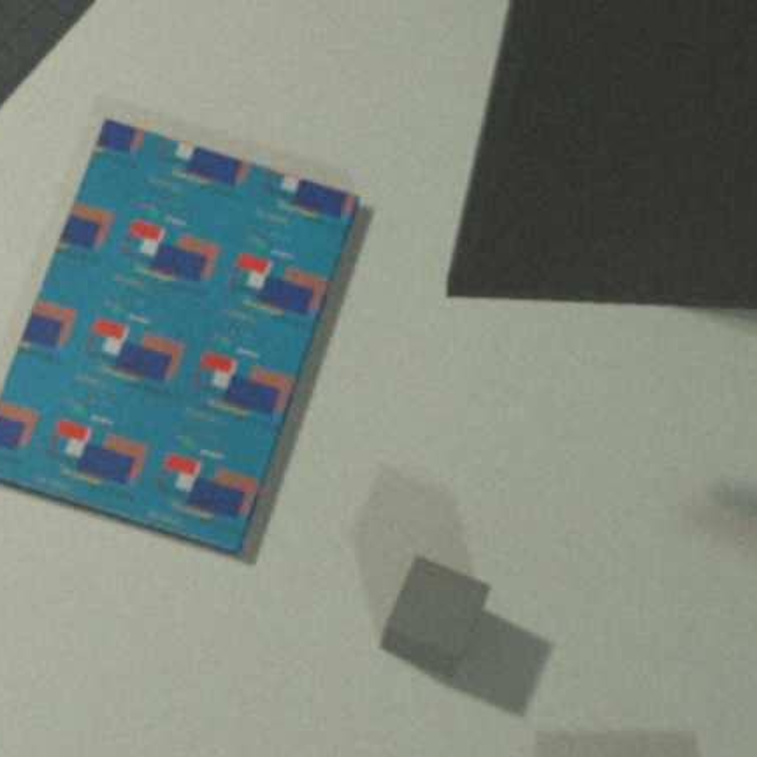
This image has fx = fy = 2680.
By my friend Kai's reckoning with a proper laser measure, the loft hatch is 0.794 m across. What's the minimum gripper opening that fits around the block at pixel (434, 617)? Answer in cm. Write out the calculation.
Distance from the camera ≈ 117.3 cm
Edges: (397, 601), (472, 632)
Size in pixels = √((472 - 397)² + (632 - 601)²) = 81 px
Real size = distance from the camera × size in pixels / focal length = 117.3 × 81 / 2680 = 3.5 cm
